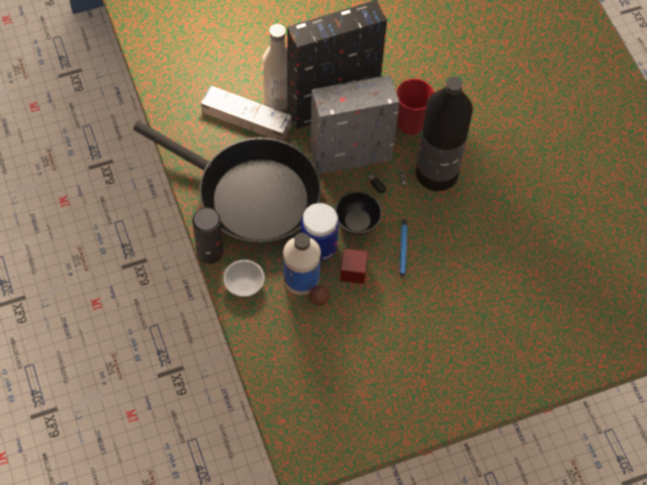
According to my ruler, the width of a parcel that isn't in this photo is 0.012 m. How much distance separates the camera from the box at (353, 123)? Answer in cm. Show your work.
True size: about 17.4 cm
Edge pixels: (310, 132), (397, 116)
Size in the image = sqrt((397 - 310)^2 + (132 - 116)^2) = 88 px
Focal length: about 1270 px
Distance = focal length * true size / size in the image = 1270 * 17.4 / 88 = 251.1 cm
